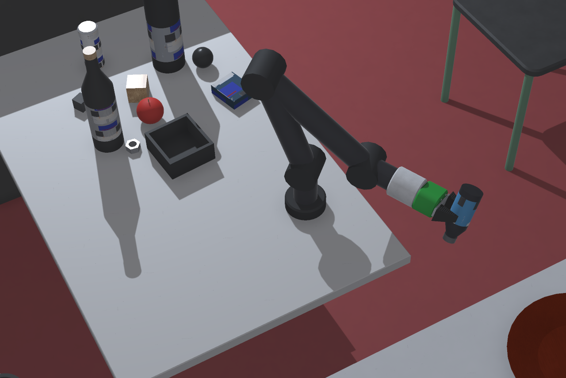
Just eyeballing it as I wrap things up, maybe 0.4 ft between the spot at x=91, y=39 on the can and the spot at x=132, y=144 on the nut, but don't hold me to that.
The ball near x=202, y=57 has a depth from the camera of 8.7 ft.
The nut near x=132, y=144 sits 8.3 ft from the camera.
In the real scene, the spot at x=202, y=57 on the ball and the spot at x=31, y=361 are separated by 3.4 ft, point to point.
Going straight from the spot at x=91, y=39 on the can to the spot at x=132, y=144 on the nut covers 1 ft.
